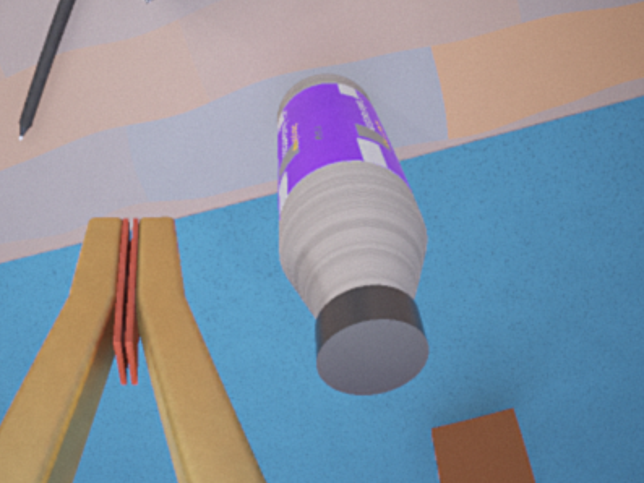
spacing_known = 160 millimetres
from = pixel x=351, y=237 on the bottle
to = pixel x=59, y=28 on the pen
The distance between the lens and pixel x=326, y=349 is 120 millimetres.
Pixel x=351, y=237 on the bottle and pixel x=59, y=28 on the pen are 160 millimetres apart.
